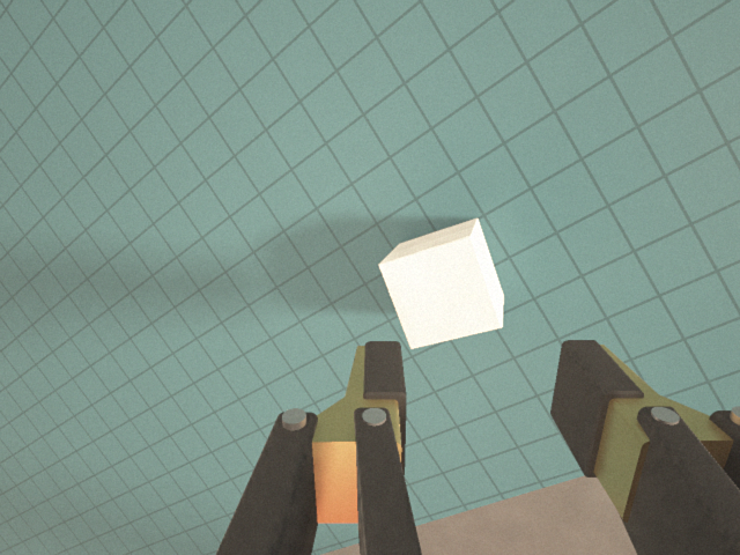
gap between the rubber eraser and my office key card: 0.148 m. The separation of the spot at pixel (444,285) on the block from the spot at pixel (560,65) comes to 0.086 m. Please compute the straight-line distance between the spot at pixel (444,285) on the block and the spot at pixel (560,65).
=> 0.086 m
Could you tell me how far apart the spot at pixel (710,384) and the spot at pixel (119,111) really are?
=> 0.277 m
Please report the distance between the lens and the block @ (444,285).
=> 0.158 m
